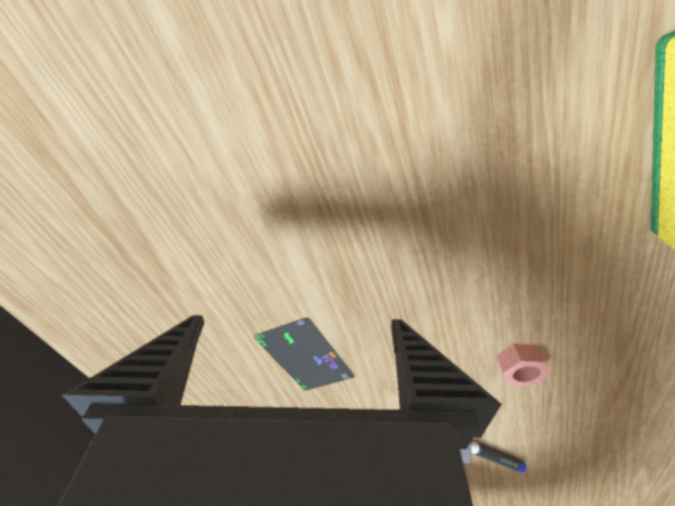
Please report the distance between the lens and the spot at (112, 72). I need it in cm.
The camera is 17.9 cm from the spot at (112, 72).
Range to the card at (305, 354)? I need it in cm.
That's 30.4 cm.
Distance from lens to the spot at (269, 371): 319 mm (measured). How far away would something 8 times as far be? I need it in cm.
Going by the figure you gave, it's 255.2 cm.
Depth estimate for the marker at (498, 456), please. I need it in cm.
37.2 cm.
